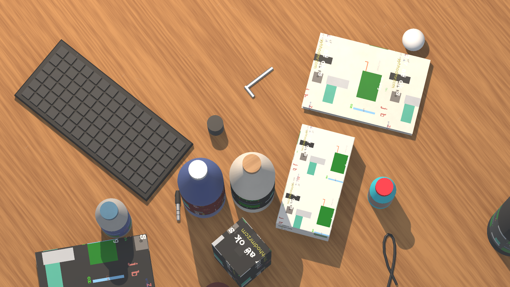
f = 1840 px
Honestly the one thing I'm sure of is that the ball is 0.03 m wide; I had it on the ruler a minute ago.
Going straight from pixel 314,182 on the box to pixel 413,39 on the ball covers 0.24 m.
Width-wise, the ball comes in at 0.03 m.
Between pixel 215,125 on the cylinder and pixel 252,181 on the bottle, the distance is 0.18 m.
